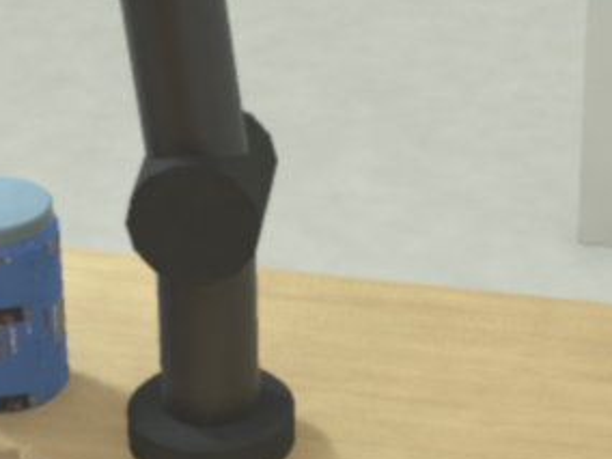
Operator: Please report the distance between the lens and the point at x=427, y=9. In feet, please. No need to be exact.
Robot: About 14 feet from the camera.
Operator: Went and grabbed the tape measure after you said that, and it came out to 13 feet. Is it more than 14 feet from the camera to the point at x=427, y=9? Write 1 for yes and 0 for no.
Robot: 0
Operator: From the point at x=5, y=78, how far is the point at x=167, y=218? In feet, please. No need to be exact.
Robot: It comes to 7 feet.
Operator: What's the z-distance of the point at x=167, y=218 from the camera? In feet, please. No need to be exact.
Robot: Depth: 5 feet.
